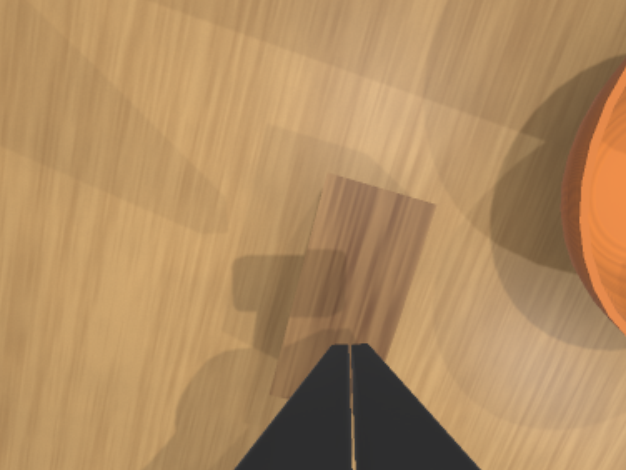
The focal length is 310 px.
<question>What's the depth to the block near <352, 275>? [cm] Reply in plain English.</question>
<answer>12.2 cm.</answer>
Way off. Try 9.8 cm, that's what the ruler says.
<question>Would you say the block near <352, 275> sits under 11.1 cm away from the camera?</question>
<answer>yep</answer>
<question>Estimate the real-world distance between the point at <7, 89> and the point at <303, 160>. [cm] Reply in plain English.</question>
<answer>Straight line: 10.1 cm.</answer>
